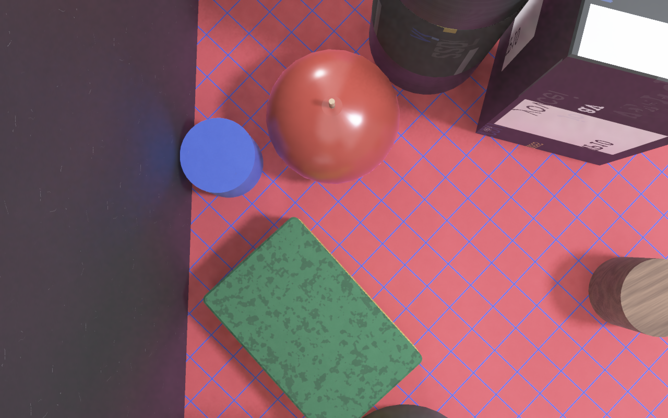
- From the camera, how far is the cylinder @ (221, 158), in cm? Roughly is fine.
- 34 centimetres
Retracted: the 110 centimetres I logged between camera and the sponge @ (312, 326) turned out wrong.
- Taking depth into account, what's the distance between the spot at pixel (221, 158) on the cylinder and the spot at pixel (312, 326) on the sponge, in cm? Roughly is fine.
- 9 centimetres
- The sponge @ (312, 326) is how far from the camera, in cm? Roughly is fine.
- 34 centimetres
